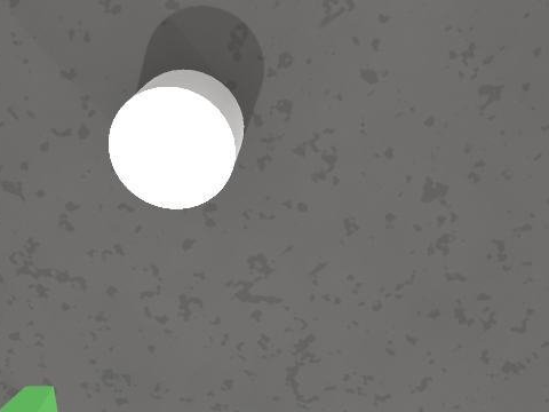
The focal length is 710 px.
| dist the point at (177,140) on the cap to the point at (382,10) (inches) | 3 |
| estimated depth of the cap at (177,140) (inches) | 8 |
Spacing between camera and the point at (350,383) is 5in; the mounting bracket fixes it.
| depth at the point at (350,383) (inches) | 5 |
